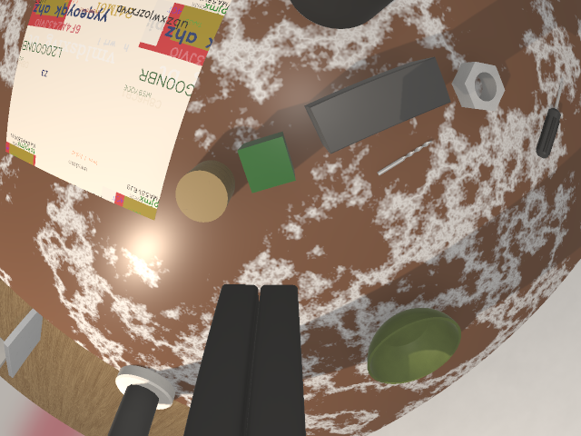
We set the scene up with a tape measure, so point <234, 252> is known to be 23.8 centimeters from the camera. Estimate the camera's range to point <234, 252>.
23.8 centimeters
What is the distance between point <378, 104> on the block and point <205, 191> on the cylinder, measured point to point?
~12.1 centimeters
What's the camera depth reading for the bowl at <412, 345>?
~28.4 centimeters
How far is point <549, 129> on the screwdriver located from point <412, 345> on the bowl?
~26.7 centimeters
